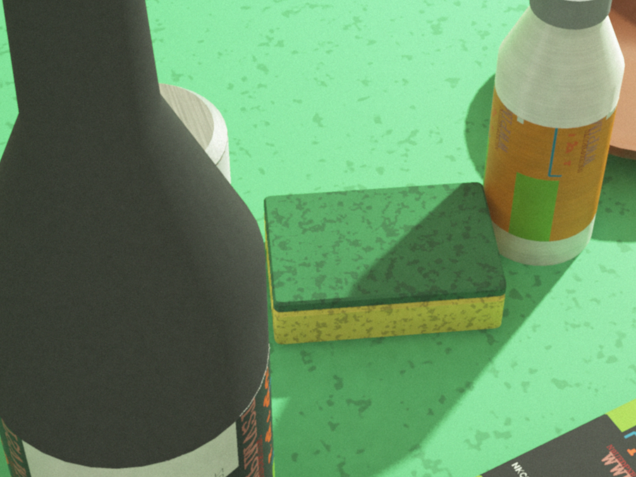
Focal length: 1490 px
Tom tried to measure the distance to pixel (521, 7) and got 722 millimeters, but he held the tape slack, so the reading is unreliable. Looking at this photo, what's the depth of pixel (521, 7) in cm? roughly 73.7 cm
